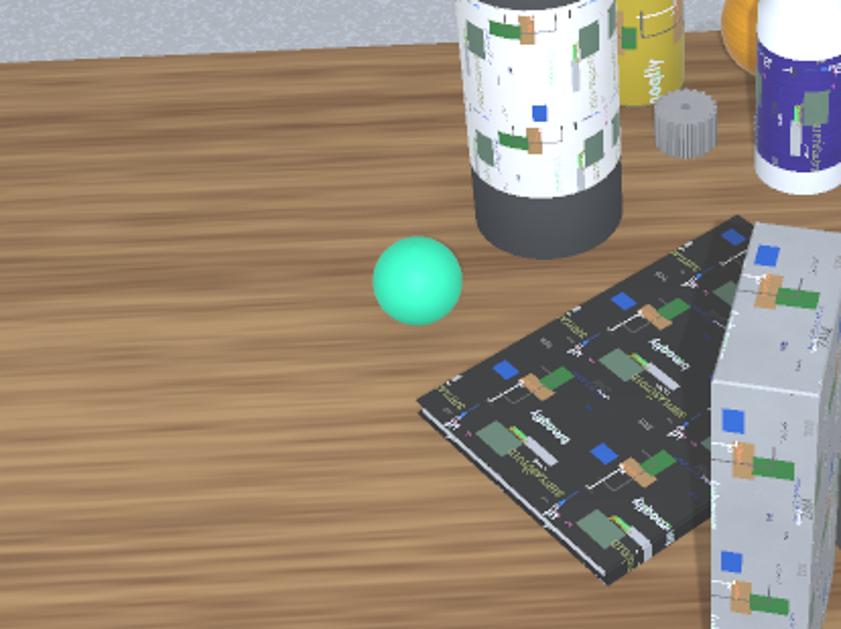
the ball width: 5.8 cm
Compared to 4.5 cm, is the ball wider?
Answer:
Yes
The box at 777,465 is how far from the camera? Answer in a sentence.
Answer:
Measured from the camera, the box at 777,465 is 98 cm away.
